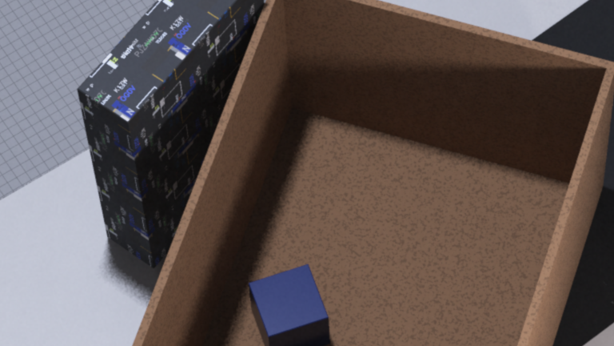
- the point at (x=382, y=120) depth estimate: 2.67 m.
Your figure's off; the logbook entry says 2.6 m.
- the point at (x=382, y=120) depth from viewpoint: 2.6 m.
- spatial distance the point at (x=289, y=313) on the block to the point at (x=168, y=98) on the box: 0.23 m.
